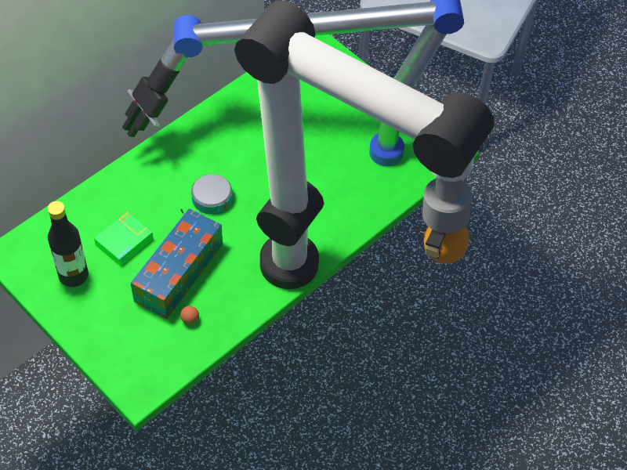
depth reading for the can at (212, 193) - 8.1 feet
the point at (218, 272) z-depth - 7.9 feet
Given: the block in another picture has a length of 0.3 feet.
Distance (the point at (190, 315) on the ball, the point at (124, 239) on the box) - 0.8 feet
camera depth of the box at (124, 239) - 7.9 feet
